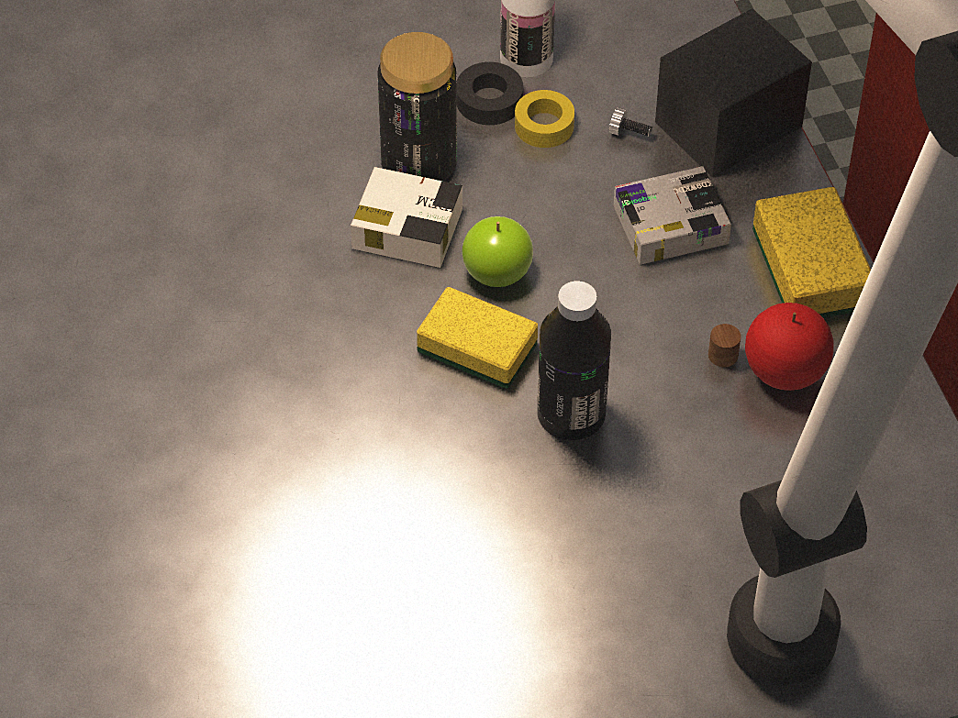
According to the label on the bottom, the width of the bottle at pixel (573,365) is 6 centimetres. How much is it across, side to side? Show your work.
Actual span = 6.0 cm (as stated)
So the width is 6.0 cm.
